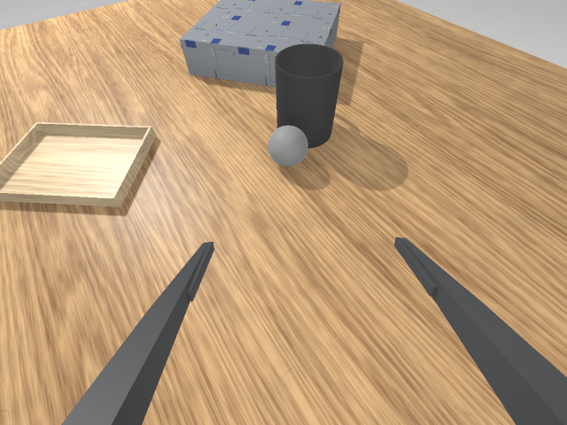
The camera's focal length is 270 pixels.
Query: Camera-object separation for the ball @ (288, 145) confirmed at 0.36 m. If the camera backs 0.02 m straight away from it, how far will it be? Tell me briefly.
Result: It works out to 0.38 m.
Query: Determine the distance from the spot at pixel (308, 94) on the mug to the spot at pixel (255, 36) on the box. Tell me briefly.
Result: Straight line: 0.24 m.
